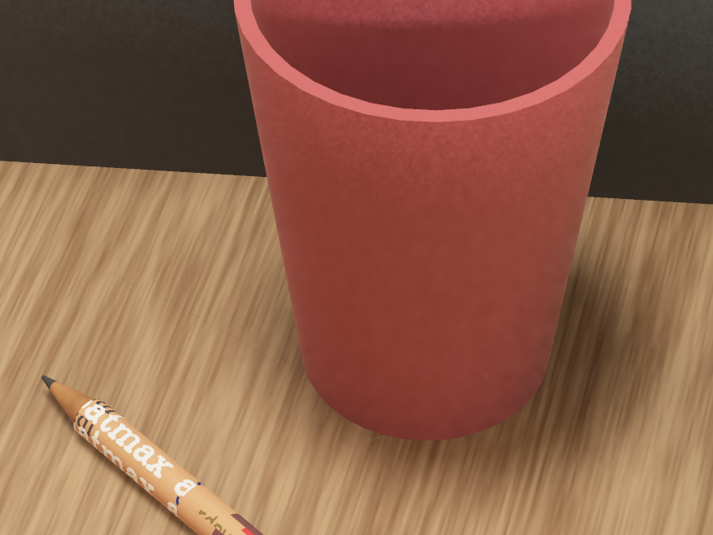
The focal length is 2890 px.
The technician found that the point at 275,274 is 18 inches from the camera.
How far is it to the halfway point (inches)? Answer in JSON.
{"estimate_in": 9}
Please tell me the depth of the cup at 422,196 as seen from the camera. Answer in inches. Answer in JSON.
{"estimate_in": 15}
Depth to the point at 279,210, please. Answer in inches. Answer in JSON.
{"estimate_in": 16}
